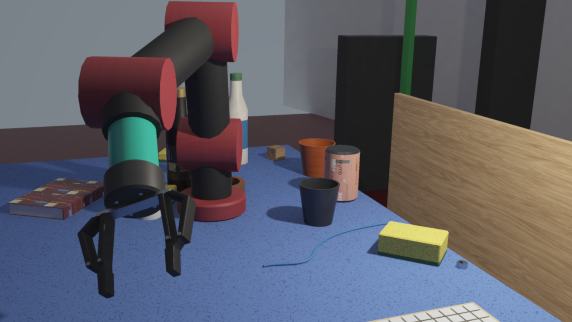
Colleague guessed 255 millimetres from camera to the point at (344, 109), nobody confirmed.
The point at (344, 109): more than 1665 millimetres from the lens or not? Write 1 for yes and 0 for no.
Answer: 1
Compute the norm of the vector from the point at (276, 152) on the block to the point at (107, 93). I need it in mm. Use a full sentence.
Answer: Taking depth into account, the point at (276, 152) on the block and the point at (107, 93) are 790 millimetres apart.
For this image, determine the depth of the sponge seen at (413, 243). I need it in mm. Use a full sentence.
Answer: The distance between the lens and the sponge seen at (413, 243) is 975 millimetres.
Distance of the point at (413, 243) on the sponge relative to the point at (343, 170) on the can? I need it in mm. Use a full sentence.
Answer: From the point at (343, 170) on the can to the point at (413, 243) on the sponge it is 306 millimetres.
